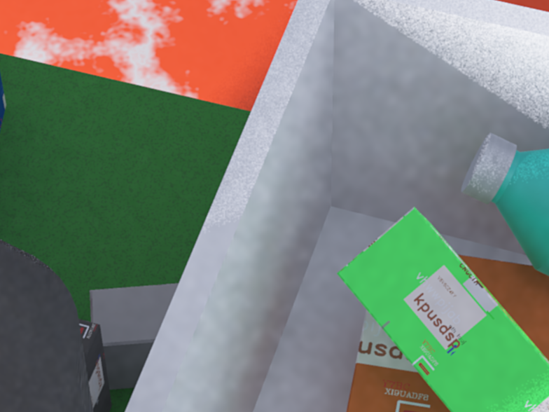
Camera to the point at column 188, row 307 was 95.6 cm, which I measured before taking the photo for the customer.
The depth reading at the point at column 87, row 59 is 232.6 cm.
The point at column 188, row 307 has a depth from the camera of 95.6 cm.
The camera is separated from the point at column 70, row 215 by 123.2 cm.
